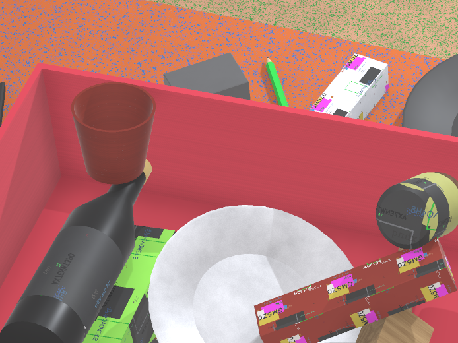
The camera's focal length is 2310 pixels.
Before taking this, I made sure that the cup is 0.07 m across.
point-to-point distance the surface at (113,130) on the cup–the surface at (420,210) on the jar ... 0.35 m
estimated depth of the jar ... 2.11 m
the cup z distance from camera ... 2.28 m
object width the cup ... 0.07 m
